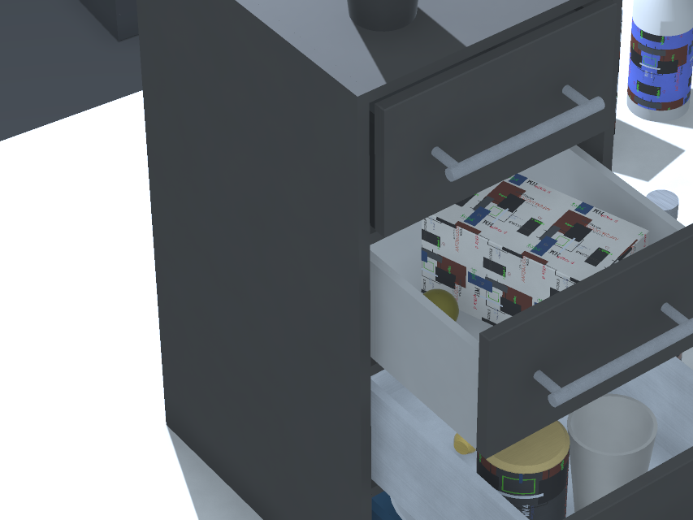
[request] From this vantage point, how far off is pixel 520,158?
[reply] 2.23 m
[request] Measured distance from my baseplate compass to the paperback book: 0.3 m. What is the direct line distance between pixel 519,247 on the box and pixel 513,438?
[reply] 0.16 m
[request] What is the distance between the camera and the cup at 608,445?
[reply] 2.32 m
